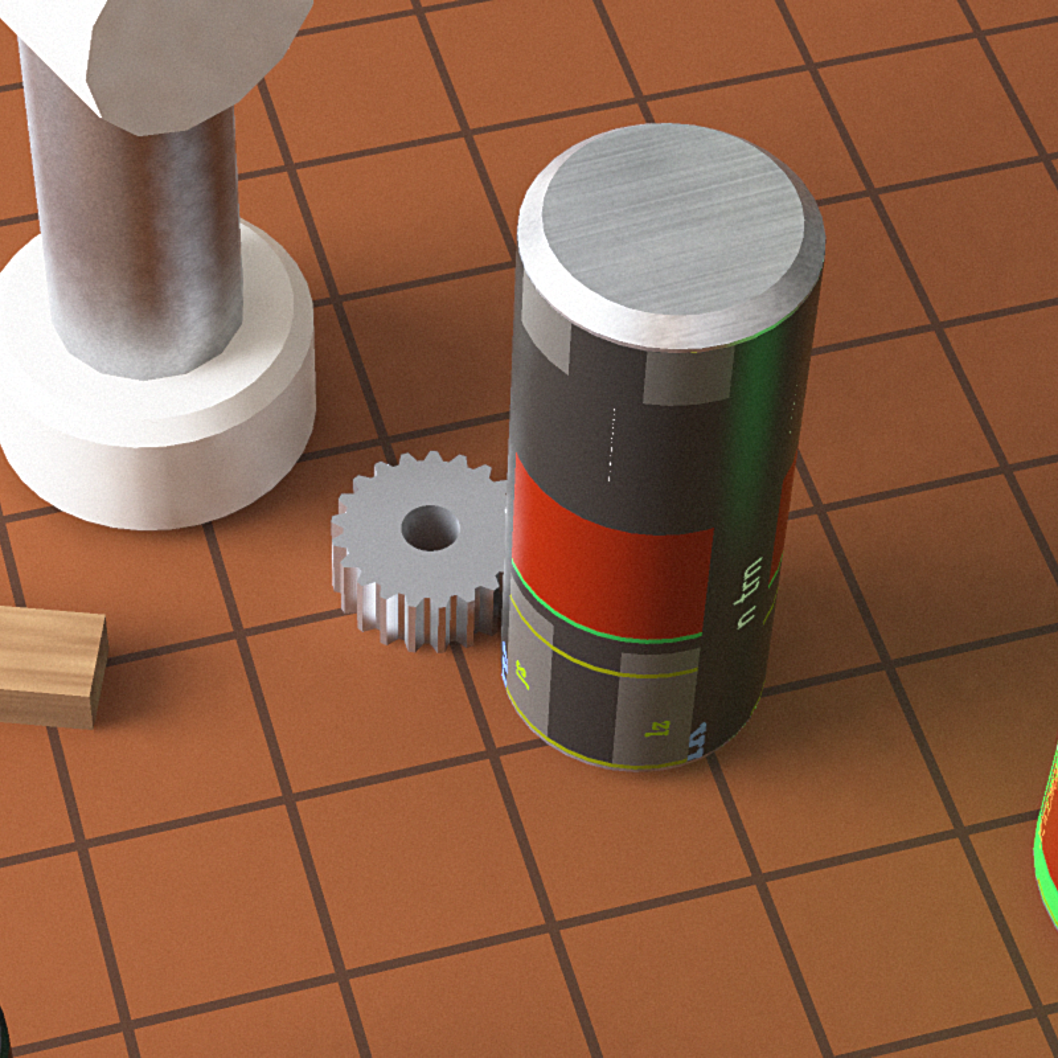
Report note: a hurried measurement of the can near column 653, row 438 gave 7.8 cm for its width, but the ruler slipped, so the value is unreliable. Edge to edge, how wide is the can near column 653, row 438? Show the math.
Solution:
Distance from the camera ≈ 62.8 cm
Opposite edges: (510, 442), (796, 453)
Apparent size = √((796 − 510)² + (453 − 442)²) = 286 px
Focal length ≈ 3490 px
Real size = distance from the camera × apparent size / focal length = 62.8 × 286 / 3490 = 5.1 cm
